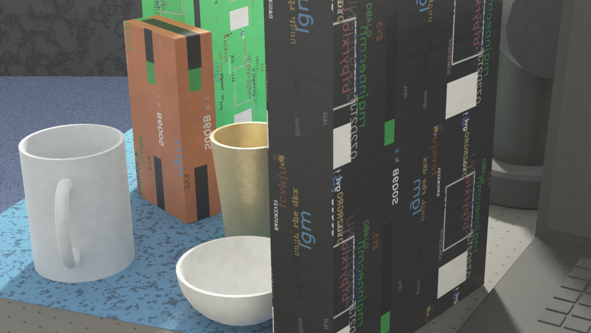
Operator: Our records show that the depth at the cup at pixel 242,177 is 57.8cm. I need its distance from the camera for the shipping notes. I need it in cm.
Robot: 57.8cm
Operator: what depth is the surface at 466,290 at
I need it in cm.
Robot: 54.7cm
